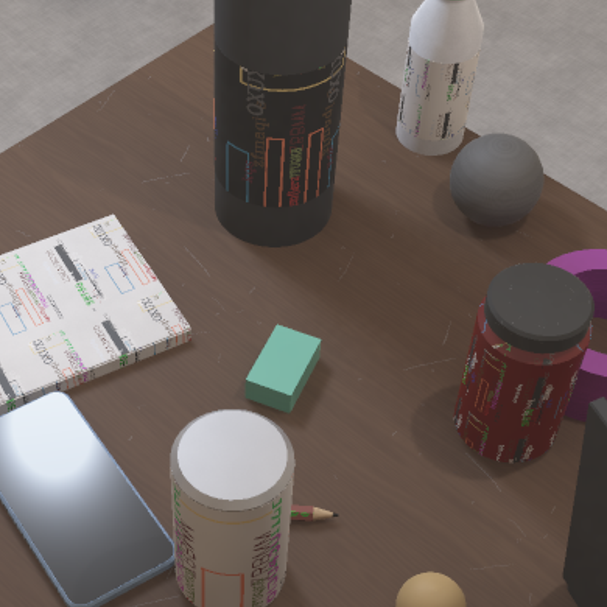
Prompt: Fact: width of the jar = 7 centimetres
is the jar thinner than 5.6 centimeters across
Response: Nope

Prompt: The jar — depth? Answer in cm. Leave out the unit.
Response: 82.9

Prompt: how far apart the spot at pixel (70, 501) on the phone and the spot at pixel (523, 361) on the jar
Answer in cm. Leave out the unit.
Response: 31.7

